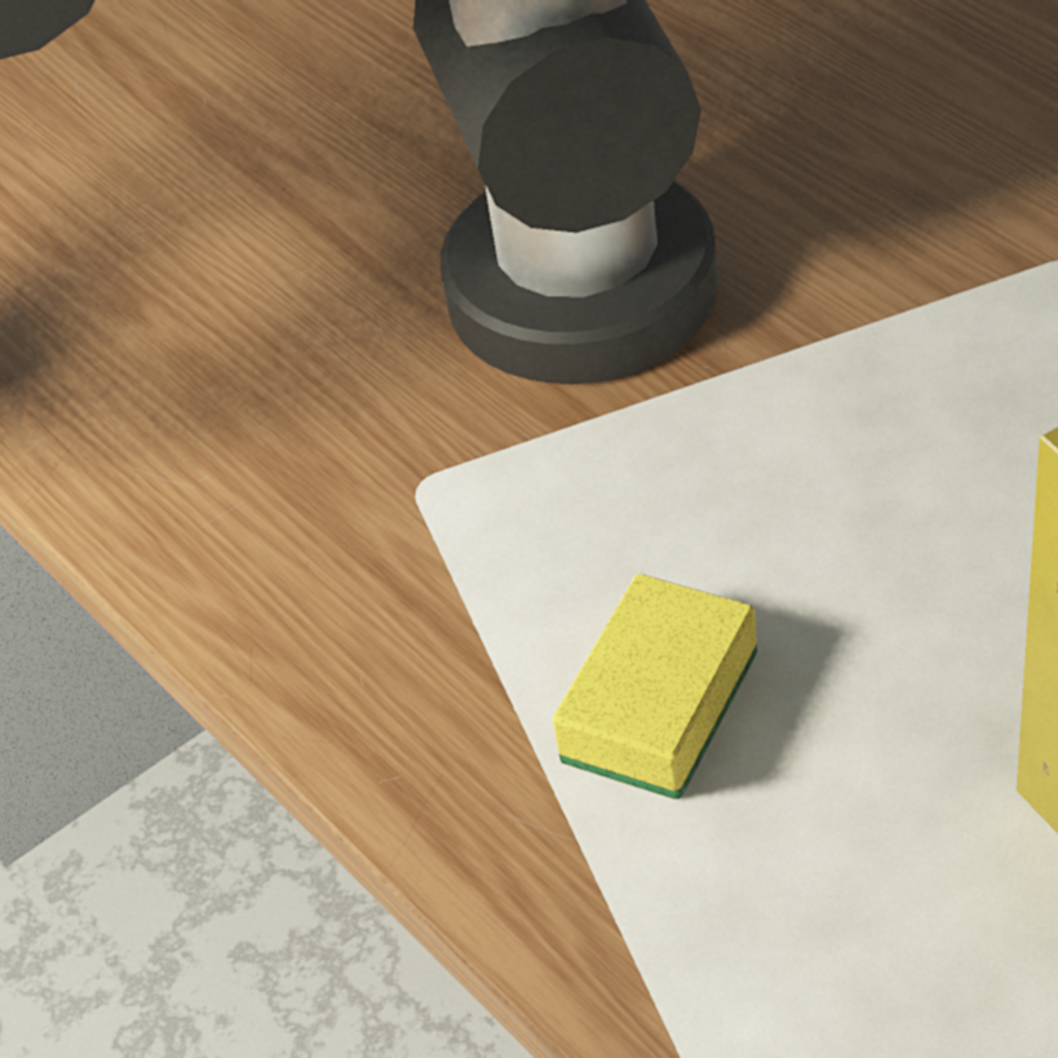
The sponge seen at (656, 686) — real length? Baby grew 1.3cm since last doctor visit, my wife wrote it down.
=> 9.2cm
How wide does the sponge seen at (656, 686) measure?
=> 6.2cm
